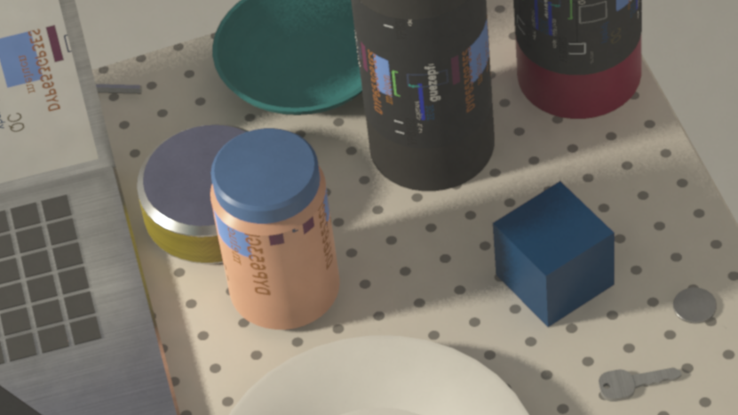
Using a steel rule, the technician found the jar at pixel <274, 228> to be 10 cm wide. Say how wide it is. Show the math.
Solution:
Physical size = 10.0 cm (from the question)
There's nothing to calculate: the width is 10.0 cm.
